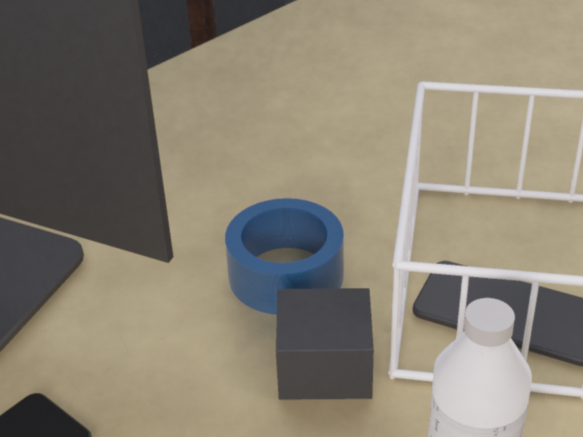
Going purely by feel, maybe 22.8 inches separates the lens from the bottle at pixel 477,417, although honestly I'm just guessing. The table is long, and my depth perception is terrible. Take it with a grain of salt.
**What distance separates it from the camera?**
Roughly 25.6 inches.

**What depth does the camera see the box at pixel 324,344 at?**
Roughly 30.8 inches.

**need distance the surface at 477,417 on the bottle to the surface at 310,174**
Roughly 17.6 inches.

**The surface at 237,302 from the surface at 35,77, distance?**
Roughly 11.1 inches.

